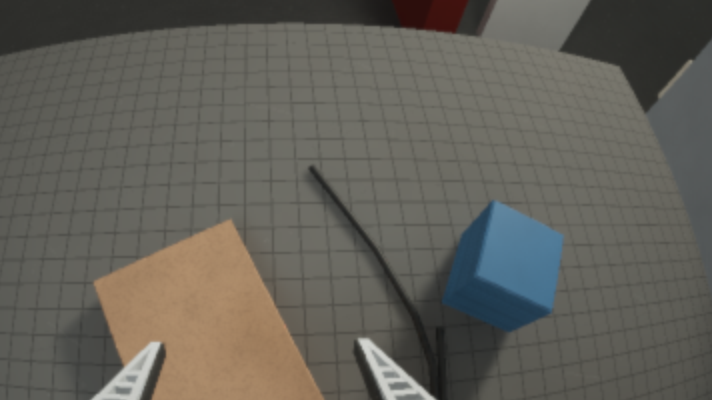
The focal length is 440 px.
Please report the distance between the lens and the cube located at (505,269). Roughly 8.5 in
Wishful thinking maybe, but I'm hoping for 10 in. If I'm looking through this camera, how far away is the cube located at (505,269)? Roughly 8.5 in
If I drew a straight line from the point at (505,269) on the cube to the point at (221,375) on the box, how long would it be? Roughly 6 in
